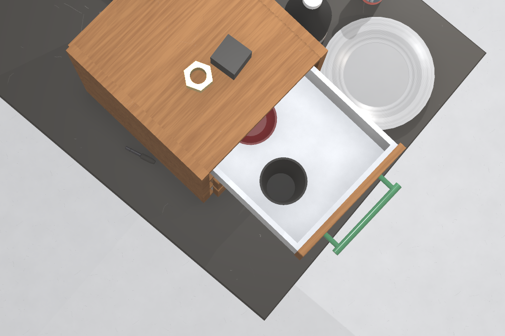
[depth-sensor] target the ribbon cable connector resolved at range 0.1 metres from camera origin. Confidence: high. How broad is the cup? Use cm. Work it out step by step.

Distance ≈ 202.9 cm
Endpoints: (259, 181), (307, 181)
Apparent span = 307 − 259 = 48 px
Focal length ≈ 1380 px
Actual span = distance × apparent span / focal length = 202.9 × 48 / 1380 = 7.1 cm
